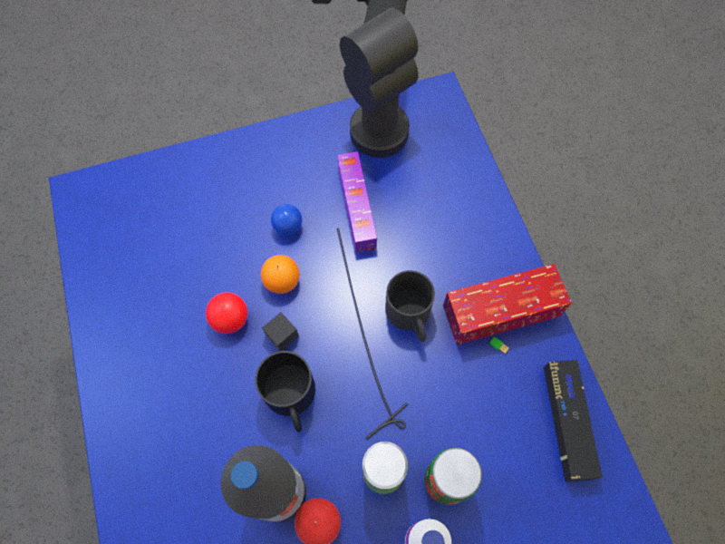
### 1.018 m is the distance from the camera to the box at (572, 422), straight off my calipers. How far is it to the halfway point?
0.509 m

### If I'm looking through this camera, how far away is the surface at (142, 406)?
about 1.072 m

